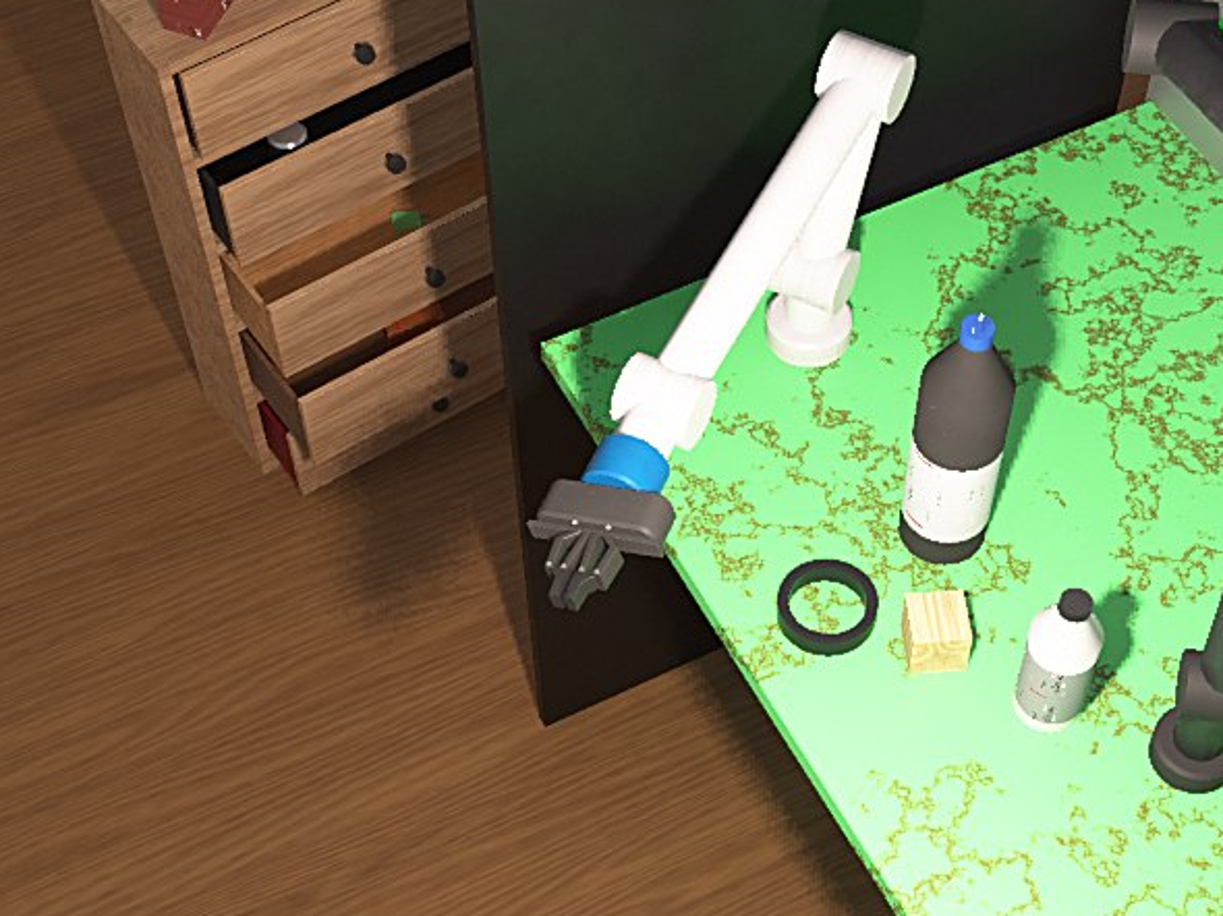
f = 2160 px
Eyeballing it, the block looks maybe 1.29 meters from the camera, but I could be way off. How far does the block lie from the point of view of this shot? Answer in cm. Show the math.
Real size: about 6.3 cm
Edges: (903, 634), (969, 629)
Size in the image = sqrt((969 - 903)^2 + (634 - 629)^2) = 66 px
Depth = focal length * real size / size in the image = 2160 * 6.3 / 66 = 206.2 cm
